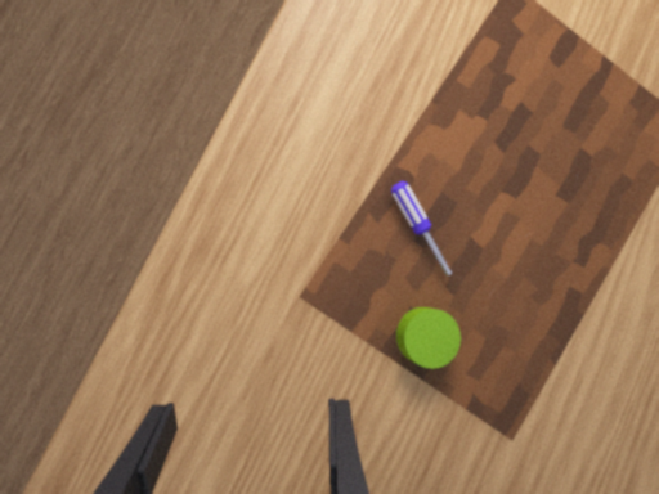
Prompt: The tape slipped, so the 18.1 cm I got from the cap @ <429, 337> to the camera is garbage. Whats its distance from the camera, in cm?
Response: 38.9 cm

